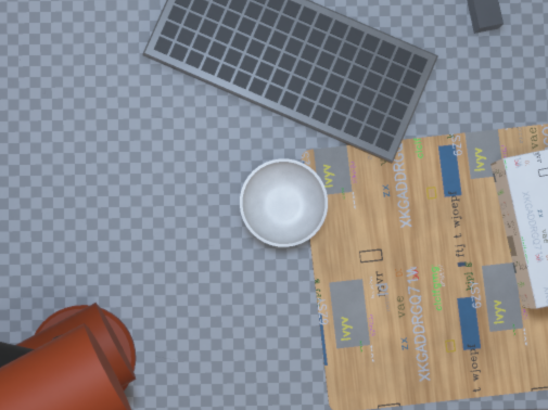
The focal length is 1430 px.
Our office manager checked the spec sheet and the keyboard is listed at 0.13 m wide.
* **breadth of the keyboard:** 0.13 m
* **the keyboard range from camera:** 1.58 m
